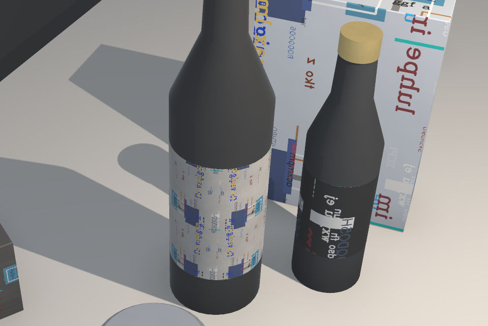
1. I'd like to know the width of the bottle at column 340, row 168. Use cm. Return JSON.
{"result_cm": 5.8}
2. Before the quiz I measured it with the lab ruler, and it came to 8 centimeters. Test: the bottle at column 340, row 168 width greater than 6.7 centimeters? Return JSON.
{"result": true}
